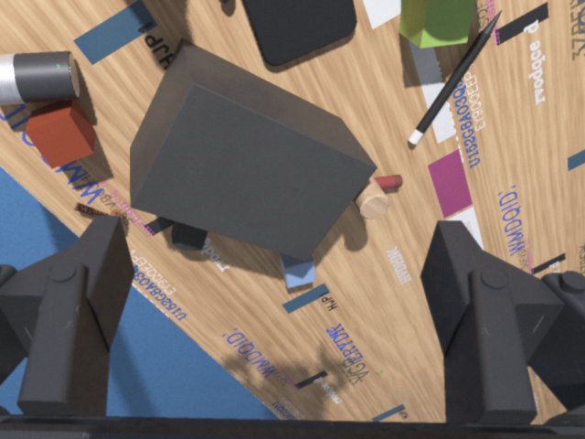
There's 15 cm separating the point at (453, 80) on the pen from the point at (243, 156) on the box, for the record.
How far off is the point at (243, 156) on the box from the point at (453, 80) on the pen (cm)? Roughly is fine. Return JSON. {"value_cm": 15}
